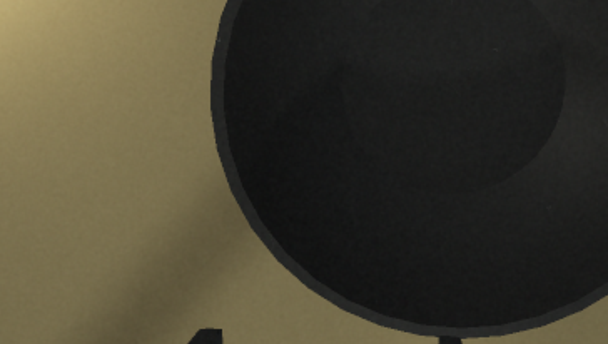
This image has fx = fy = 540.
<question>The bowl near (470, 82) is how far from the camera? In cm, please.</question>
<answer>The depth is 14.1 centimeters.</answer>
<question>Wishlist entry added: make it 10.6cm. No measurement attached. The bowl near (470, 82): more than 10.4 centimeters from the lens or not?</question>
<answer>Yes</answer>
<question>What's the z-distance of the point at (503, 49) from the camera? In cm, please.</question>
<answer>Roughly 13.7 centimeters.</answer>
